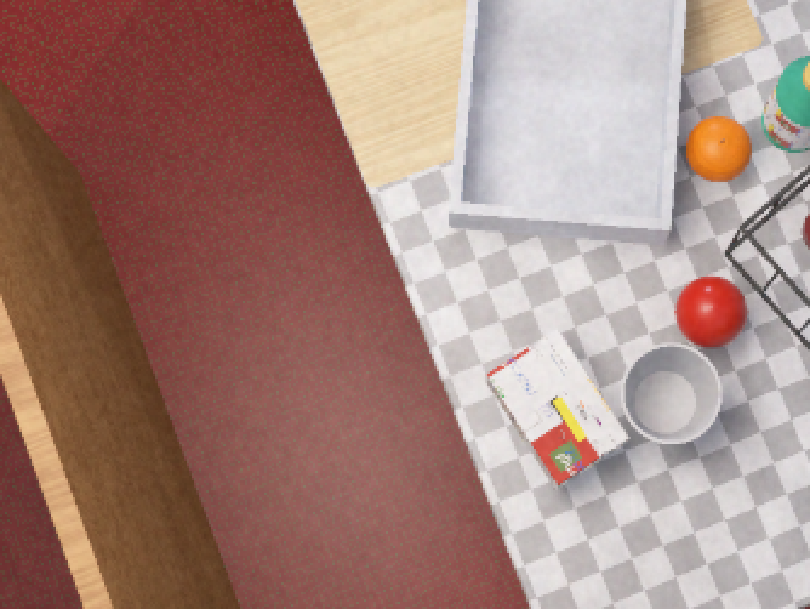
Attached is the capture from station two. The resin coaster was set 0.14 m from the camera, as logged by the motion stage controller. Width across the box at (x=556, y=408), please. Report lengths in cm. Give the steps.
Depth ≈ 193.5 cm
Edge pixels: (520, 432), (593, 384)
Apparent size = √((593 - 520)² + (432 - 384)²) = 87 px
Focal length ≈ 2180 px
Real size = depth × apparent size / focal length = 193.5 × 87 / 2180 = 7.7 cm
